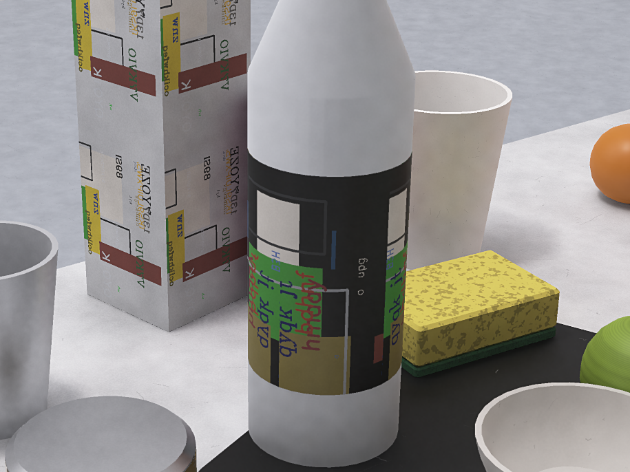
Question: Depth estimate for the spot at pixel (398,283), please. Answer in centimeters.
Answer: 63.8 cm.

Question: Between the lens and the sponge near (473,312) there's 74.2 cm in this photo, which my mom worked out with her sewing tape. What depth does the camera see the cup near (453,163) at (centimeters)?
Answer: 82 cm.

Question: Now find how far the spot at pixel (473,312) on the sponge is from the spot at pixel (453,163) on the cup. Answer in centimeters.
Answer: 11.6 cm.

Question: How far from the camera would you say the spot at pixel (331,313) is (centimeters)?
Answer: 62.2 cm.

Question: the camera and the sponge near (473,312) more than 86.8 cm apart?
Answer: No.

